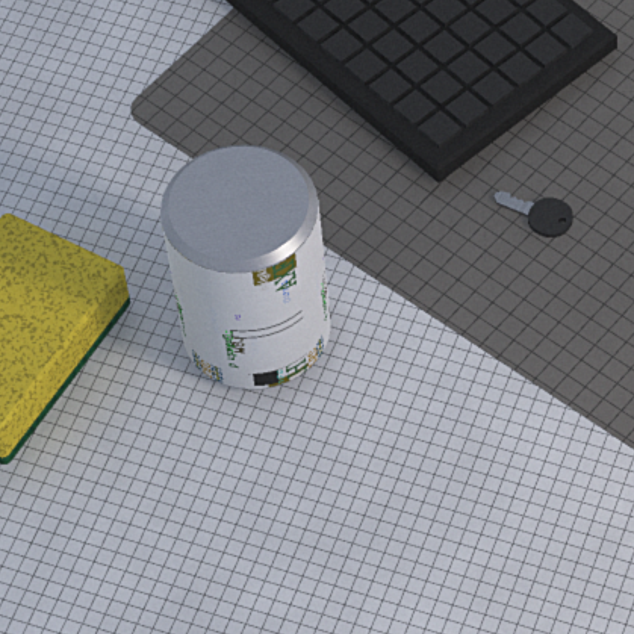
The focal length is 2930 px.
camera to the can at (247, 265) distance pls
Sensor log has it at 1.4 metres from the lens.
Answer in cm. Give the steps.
Depth: about 140.0 cm (your figure)
There's nothing to calculate: the depth is 140.0 cm.
